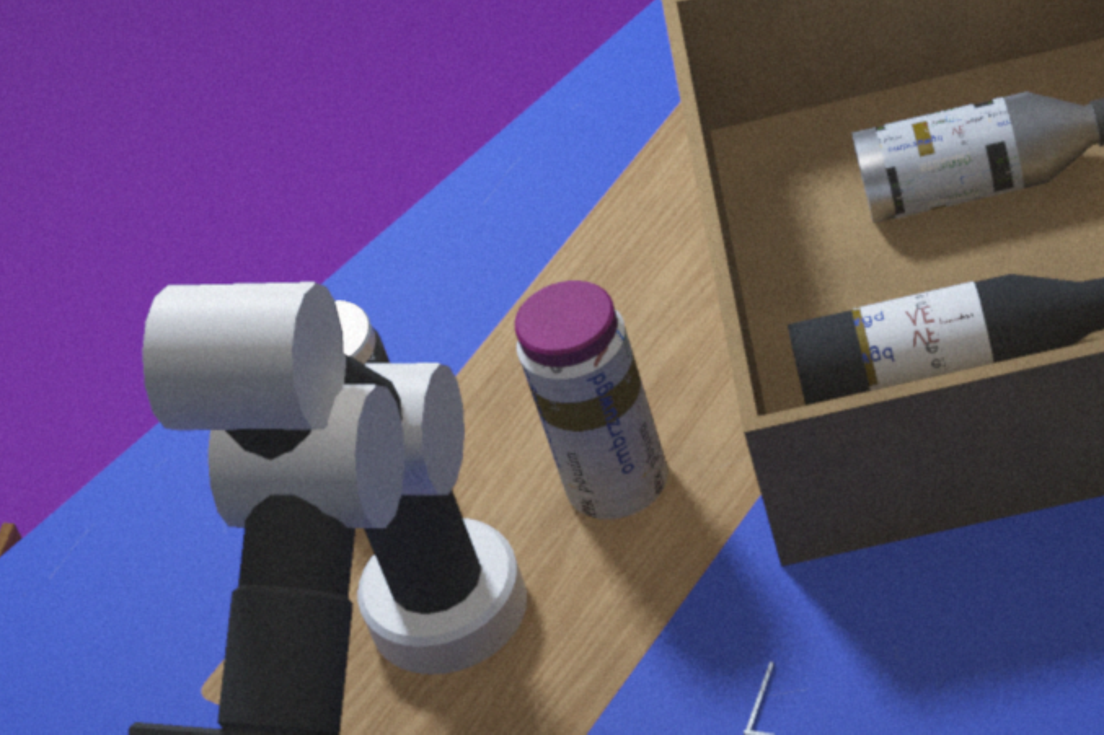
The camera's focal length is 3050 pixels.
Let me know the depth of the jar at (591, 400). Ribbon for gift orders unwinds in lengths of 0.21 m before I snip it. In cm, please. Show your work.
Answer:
Physical size ≈ 6.2 cm
Edge pixels: (540, 416), (641, 383)
Apparent size = √((641 − 540)² + (416 − 383)²) = 106 px
Distance = focal length × physical size / apparent size = 3050 × 6.2 / 106 = 178.4 cm
